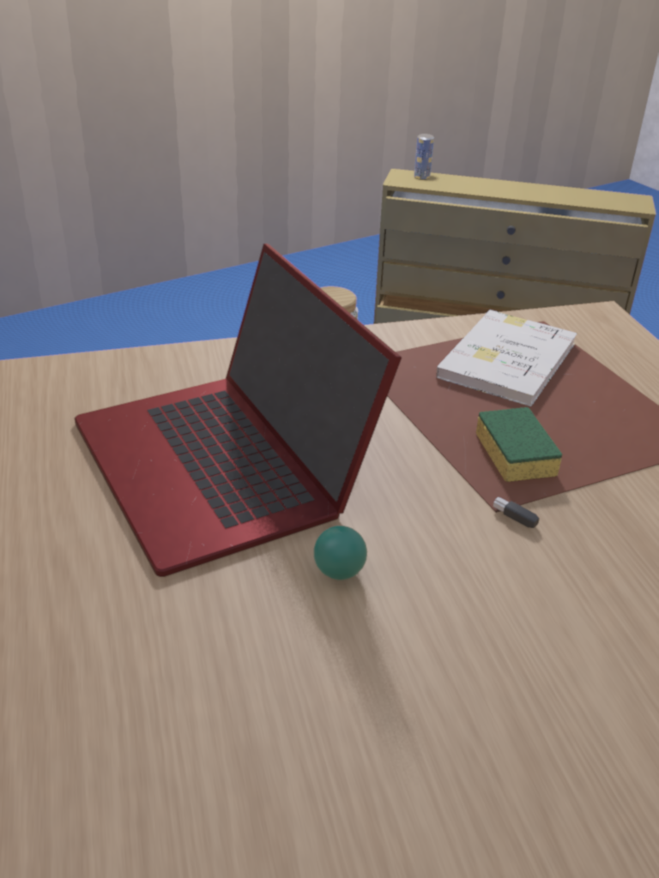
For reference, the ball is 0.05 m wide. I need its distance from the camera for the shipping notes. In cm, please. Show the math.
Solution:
Actual size ≈ 5.0 cm (your figure)
Edge pixels: (313, 553), (366, 553)
Size in the image = 366 − 313 = 53 px
Focal length ≈ 870 px
Depth = focal length × actual size ÷ size in the image = 870 × 5.0 ÷ 53 = 82.1 cm
